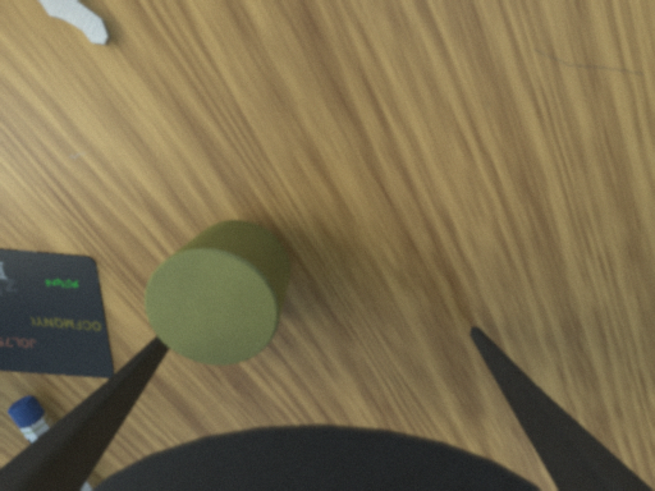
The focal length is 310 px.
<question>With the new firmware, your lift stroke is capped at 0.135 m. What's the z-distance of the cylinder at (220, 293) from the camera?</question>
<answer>Around 0.081 m</answer>
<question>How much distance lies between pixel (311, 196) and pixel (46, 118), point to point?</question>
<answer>Around 0.084 m</answer>
